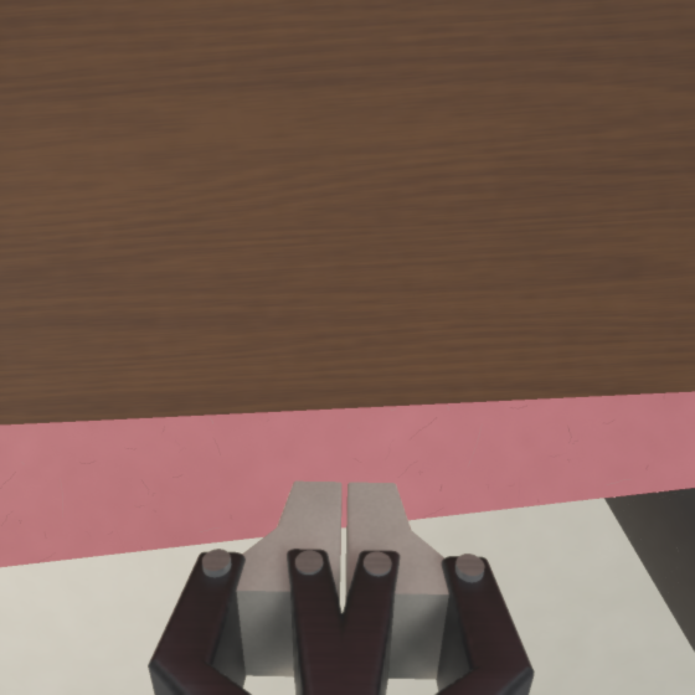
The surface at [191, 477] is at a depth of 0.223 m.
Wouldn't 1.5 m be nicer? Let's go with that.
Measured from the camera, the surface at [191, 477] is 0.223 m away.
